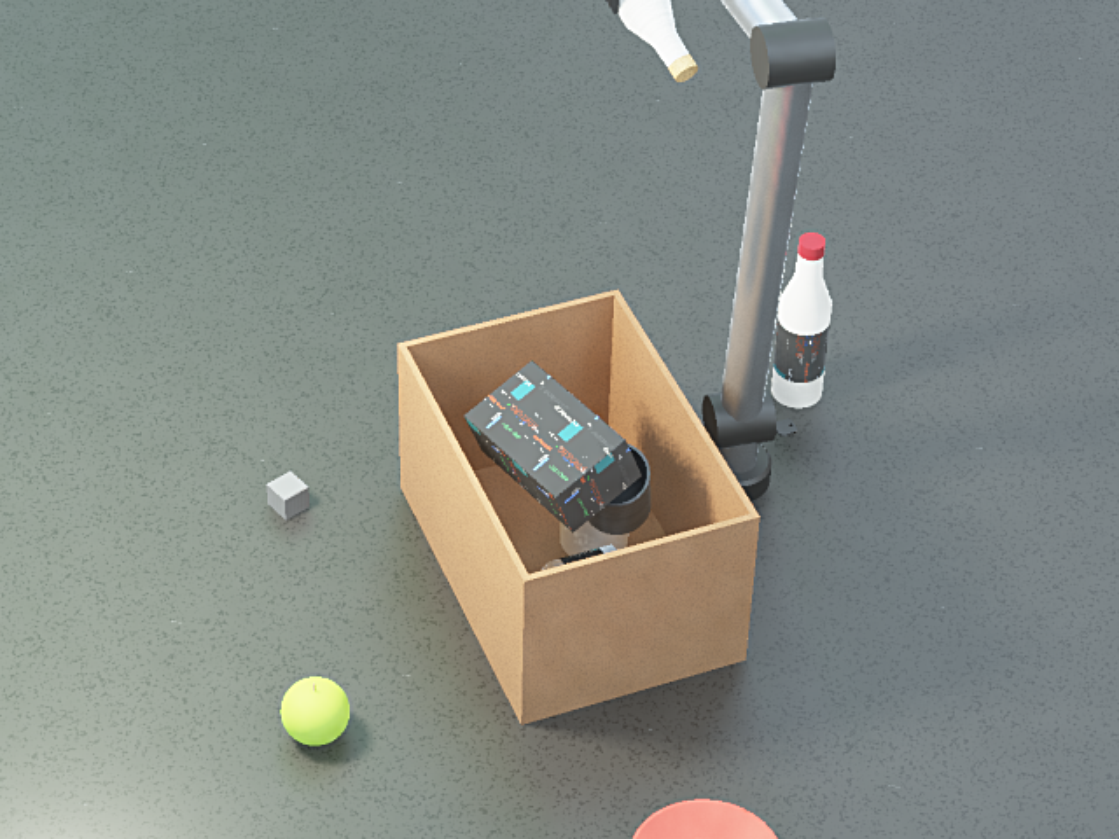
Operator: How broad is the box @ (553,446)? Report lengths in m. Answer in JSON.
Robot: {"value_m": 0.11}
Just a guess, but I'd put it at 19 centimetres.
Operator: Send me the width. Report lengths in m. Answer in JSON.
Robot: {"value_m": 0.11}
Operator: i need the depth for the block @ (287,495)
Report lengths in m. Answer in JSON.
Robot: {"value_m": 3.31}
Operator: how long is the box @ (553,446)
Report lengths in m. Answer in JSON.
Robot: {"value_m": 0.18}
